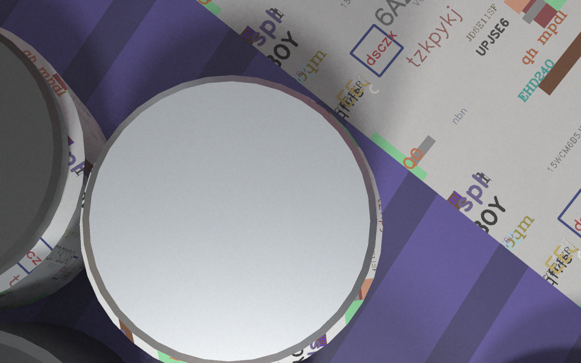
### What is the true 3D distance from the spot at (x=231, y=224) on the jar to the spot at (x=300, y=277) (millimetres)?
About 22 mm.

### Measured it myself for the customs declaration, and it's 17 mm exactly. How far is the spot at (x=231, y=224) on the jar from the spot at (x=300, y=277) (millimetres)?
17 mm

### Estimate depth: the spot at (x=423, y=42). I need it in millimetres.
The depth is 329 mm.

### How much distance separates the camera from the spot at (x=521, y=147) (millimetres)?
The camera is 326 mm from the spot at (x=521, y=147).

